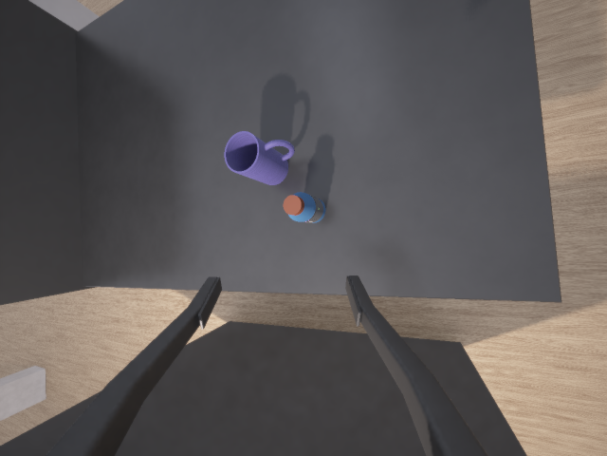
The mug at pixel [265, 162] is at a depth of 38.3 cm.
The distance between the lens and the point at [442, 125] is 36.2 cm.
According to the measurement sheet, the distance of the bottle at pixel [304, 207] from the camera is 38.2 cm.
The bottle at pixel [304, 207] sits 38.2 cm from the camera.
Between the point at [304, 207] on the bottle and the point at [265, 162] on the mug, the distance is 11.2 cm.
